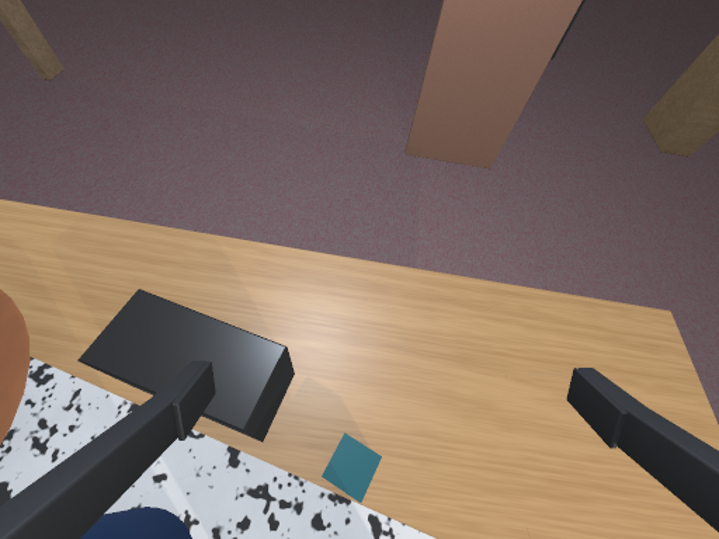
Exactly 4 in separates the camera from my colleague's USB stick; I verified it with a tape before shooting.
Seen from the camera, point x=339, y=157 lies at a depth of 54.9 in.
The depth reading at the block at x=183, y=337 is 8.3 in.
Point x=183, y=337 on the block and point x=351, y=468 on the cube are 5.5 in apart.
